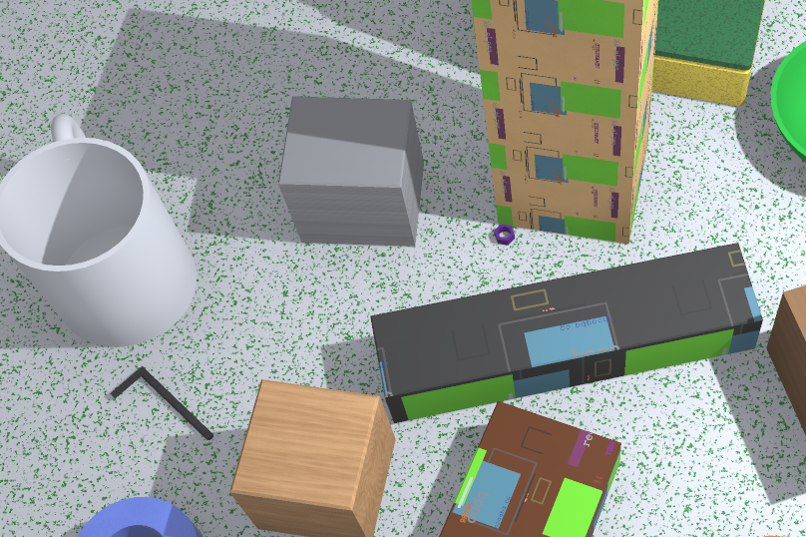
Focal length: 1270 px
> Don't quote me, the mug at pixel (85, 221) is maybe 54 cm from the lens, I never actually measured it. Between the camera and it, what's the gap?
66.6 cm.
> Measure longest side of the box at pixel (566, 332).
18.8 cm.
